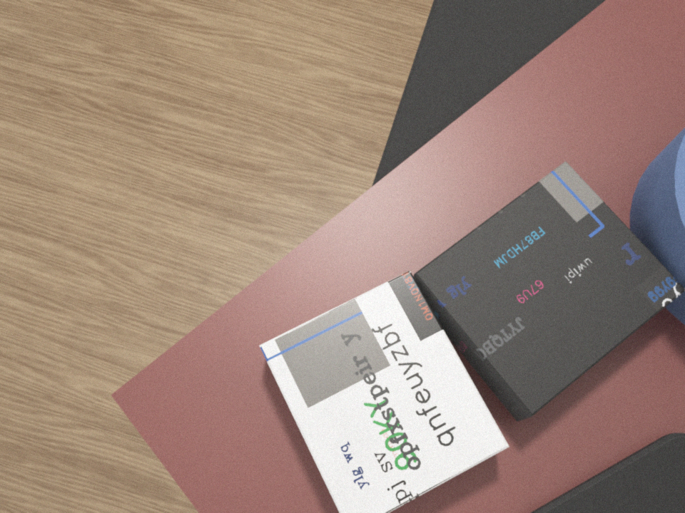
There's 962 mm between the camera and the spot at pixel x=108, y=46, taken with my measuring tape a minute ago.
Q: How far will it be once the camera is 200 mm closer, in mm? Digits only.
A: 762
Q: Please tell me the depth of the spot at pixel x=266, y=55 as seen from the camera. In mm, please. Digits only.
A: 957
